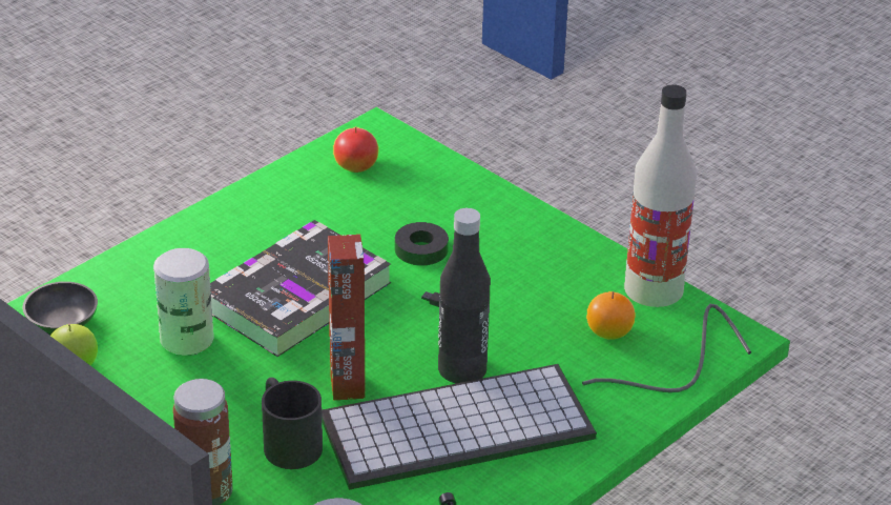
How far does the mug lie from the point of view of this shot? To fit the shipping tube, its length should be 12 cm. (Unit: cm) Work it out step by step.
Actual size ~ 10.2 cm
Opposite edges: (292, 380), (292, 468)
Apparent size = 468 - 380 = 88 px
Focal length ~ 2020 px
Distance = focal length * actual size / apparent size = 2020 * 10.2 / 88 = 234.1 cm
